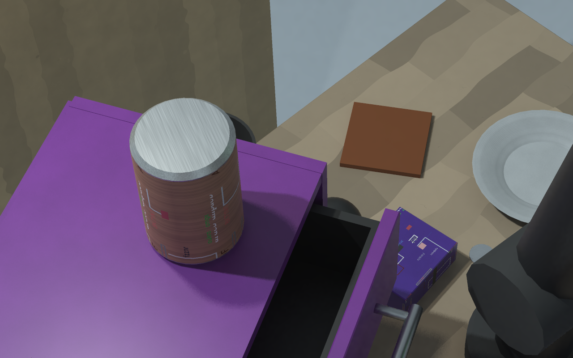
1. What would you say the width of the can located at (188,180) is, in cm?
7.2 centimetres
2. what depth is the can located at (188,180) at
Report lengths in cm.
95 centimetres
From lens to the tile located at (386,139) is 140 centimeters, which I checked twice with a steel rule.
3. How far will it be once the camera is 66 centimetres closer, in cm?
74 centimetres
